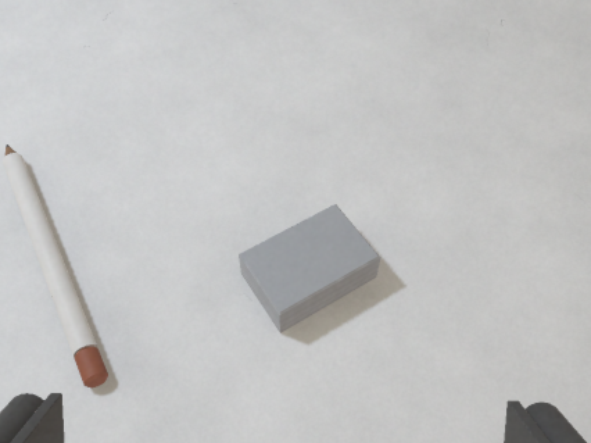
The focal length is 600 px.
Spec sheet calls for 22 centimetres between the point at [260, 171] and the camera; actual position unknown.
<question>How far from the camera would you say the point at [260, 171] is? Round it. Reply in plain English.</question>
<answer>The z-distance from the camera to the point at [260, 171] is 25 centimetres.</answer>
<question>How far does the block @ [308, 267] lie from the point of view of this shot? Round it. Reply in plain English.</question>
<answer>The depth at the block @ [308, 267] is 21 centimetres.</answer>
